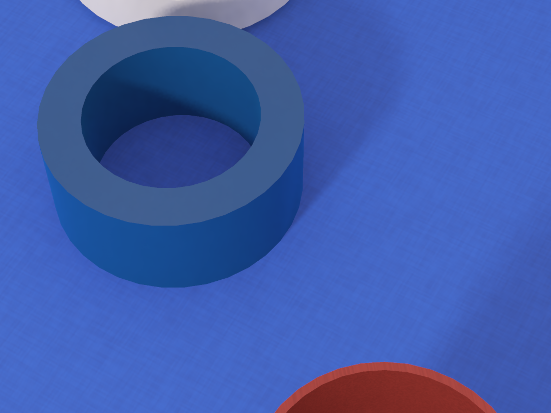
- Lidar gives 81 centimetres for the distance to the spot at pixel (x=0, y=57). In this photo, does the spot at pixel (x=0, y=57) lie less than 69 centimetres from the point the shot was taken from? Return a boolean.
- false
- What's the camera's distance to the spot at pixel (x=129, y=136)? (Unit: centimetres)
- about 77 centimetres
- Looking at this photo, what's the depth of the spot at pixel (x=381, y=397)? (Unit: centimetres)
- about 55 centimetres
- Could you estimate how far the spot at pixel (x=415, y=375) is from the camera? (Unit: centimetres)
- about 54 centimetres
